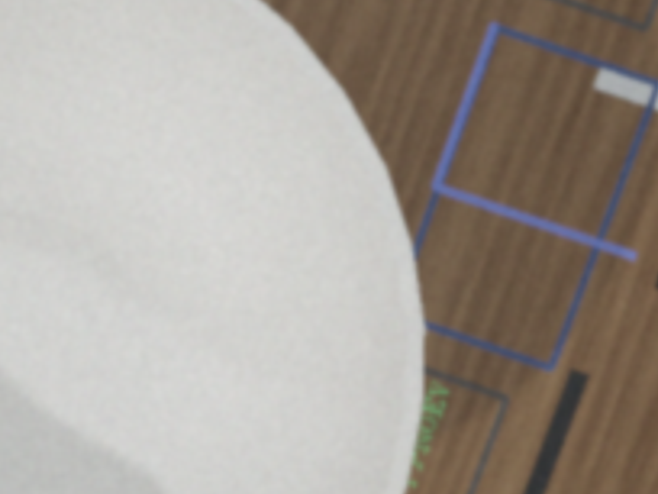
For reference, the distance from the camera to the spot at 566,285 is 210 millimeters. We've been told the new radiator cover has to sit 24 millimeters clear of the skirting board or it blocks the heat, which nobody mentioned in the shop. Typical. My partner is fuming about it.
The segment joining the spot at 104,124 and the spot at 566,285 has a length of 118 millimeters.
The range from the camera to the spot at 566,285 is 210 millimeters.
